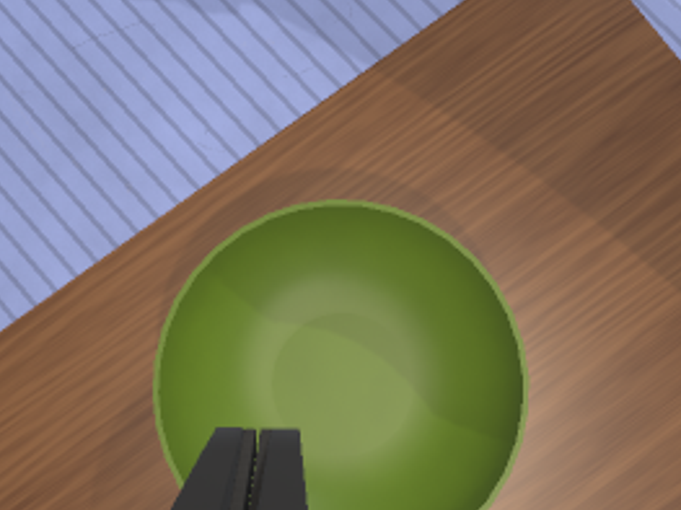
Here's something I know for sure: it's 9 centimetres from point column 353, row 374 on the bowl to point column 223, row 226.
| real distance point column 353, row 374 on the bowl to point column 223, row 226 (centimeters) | 9 |
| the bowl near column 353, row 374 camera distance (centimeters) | 40 |
